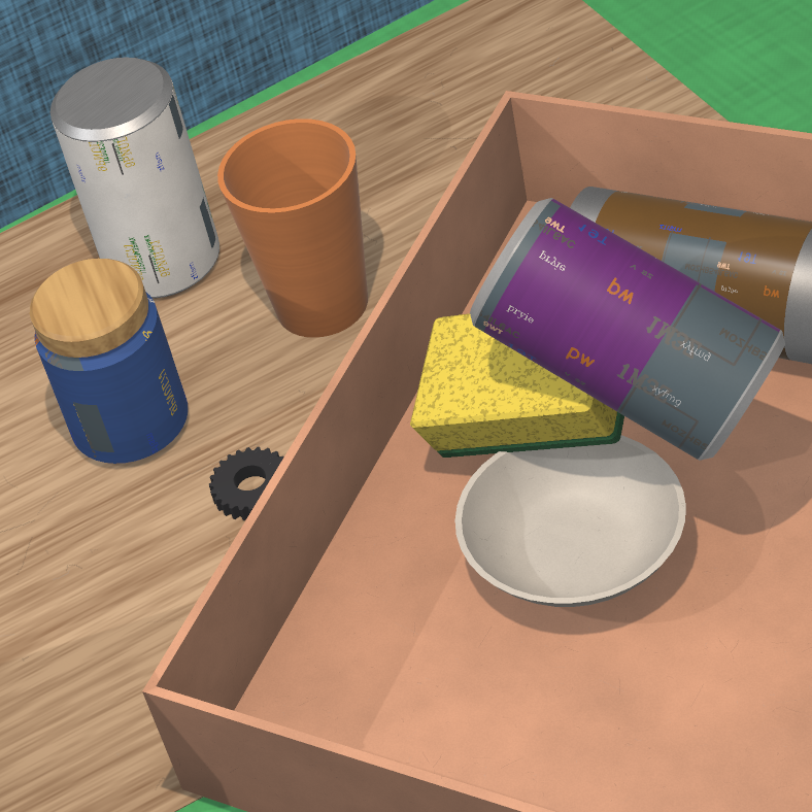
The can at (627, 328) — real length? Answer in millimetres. 121 millimetres
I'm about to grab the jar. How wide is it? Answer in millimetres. 62 millimetres
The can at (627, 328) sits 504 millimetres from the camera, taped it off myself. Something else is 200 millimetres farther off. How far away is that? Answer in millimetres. 704 millimetres
